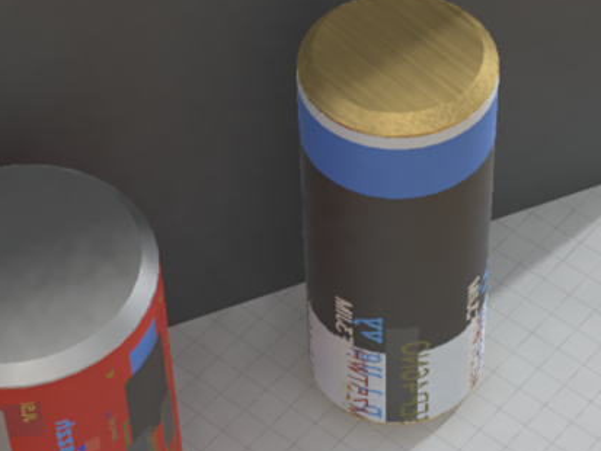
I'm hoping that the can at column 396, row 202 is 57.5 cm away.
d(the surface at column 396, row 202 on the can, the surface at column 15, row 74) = 10.7 cm
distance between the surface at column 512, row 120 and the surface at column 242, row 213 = 9 cm
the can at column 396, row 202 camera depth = 57.7 cm
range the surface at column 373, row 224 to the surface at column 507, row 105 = 10.3 cm
